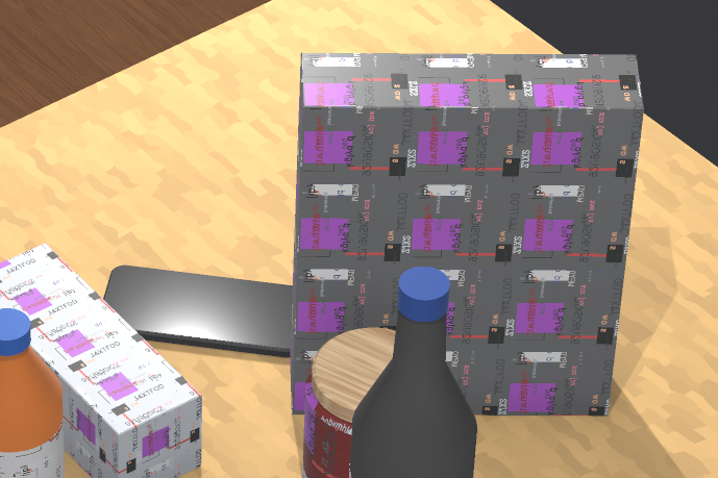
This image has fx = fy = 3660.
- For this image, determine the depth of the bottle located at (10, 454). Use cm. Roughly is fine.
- 230 cm.
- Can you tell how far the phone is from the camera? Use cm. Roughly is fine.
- 256 cm.
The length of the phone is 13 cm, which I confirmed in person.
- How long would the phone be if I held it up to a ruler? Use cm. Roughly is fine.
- 13 cm.
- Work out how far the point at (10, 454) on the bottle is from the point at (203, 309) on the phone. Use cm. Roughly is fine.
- 29 cm.
